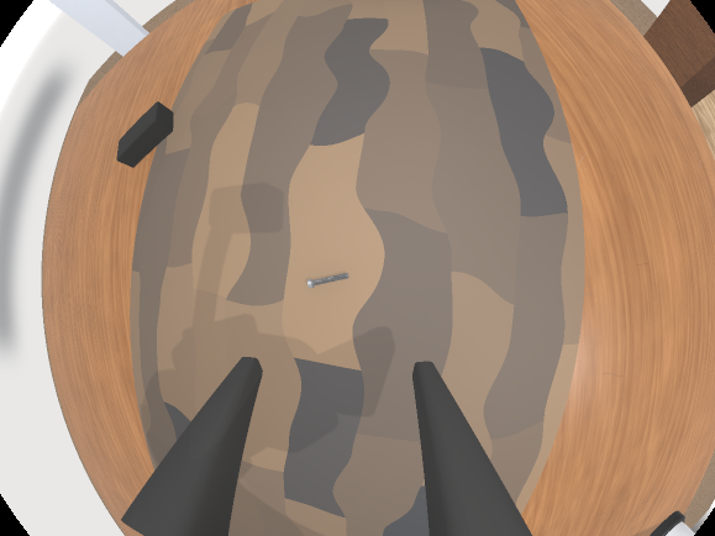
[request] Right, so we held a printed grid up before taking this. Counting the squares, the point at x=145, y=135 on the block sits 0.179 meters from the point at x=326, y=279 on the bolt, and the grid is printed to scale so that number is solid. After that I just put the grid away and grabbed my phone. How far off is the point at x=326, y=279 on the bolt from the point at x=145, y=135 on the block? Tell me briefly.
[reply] 0.179 meters
